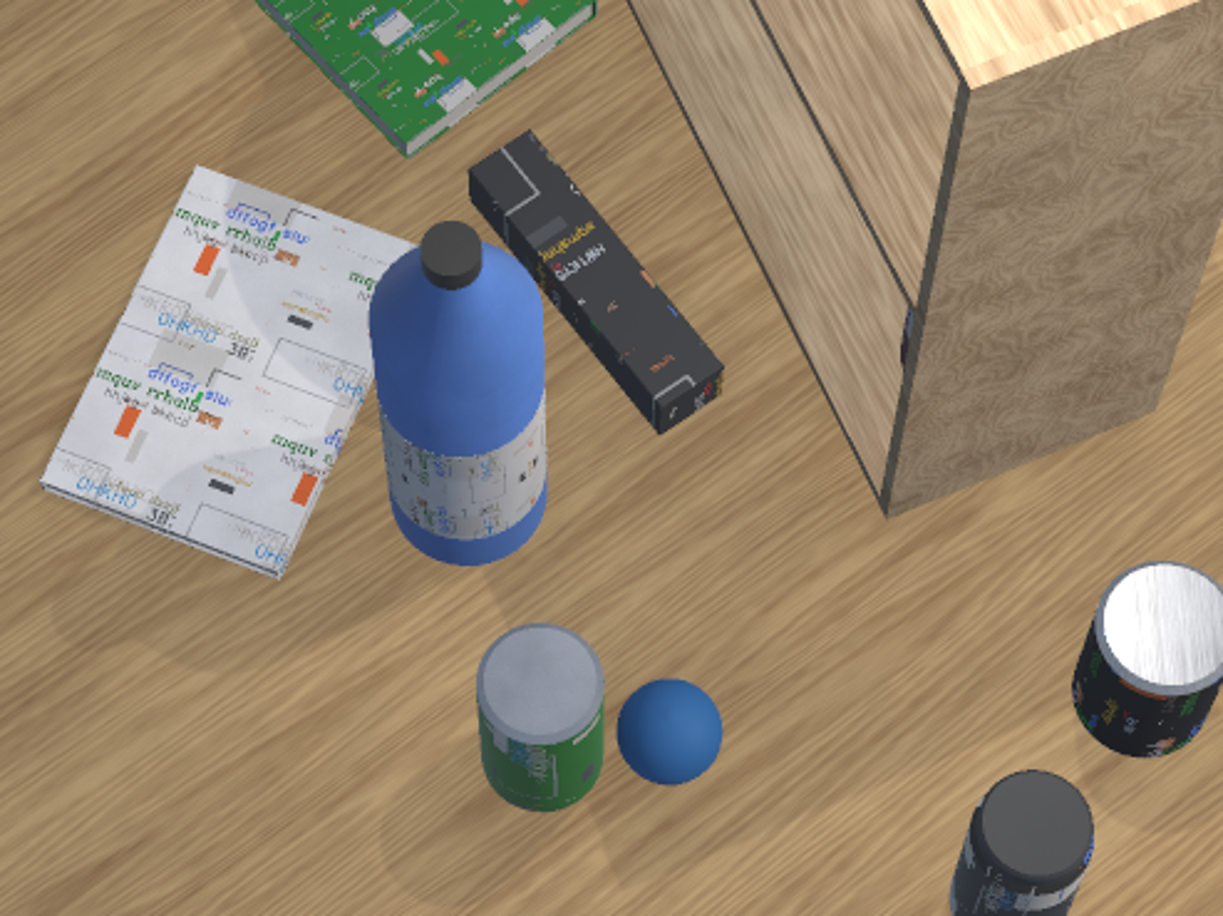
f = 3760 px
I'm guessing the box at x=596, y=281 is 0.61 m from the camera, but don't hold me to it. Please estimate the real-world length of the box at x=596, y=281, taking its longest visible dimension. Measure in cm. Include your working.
Depth ~ 211.8 cm
Endpoints: (492, 153), (698, 409)
Apparent size = sqrt((698 - 492)**2 + (409 - 153)**2) = 329 px
Real size = depth * apparent size / focal length = 211.8 * 329 / 3760 = 18.5 cm
